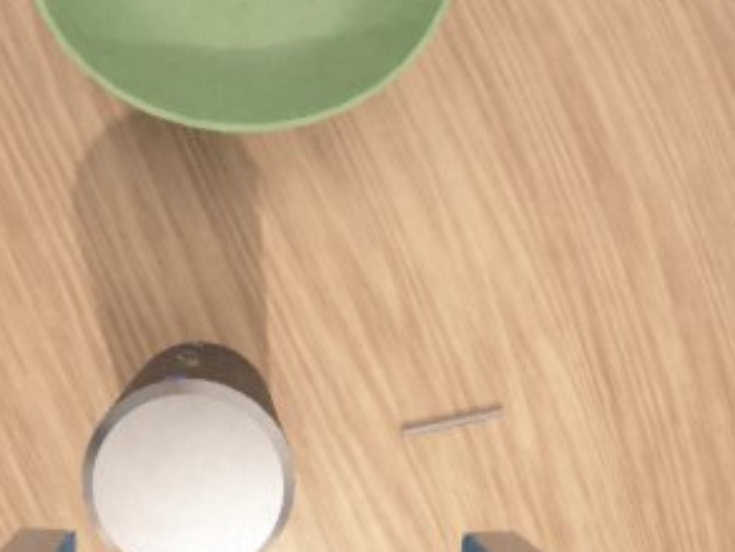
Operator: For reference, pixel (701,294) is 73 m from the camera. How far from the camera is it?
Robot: I think there's been a mix-up: it looks like 0.39 m, not 73 m.
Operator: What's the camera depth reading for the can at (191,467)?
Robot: Looks like 0.225 m.
